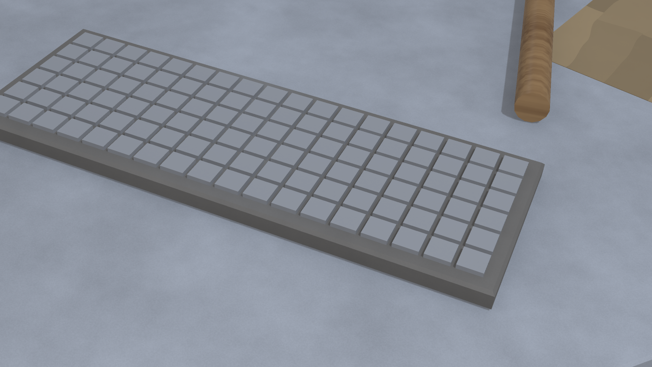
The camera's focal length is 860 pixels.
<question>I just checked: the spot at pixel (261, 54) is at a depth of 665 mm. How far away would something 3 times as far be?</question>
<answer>1995 mm</answer>
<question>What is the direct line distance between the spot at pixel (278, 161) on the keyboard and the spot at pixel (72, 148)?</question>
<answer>130 mm</answer>
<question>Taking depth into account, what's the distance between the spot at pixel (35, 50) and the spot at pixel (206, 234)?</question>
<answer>246 mm</answer>
